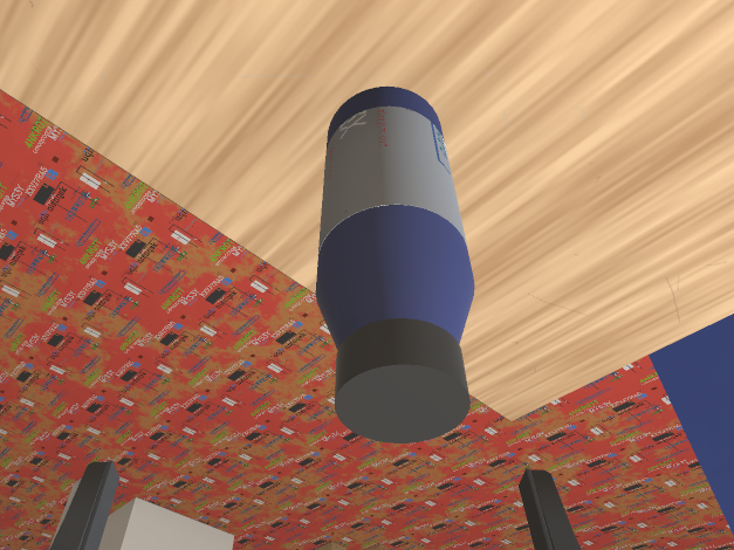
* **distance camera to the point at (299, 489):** 2.173 metres
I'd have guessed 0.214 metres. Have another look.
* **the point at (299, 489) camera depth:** 2.173 metres
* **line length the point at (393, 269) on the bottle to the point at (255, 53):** 0.102 metres
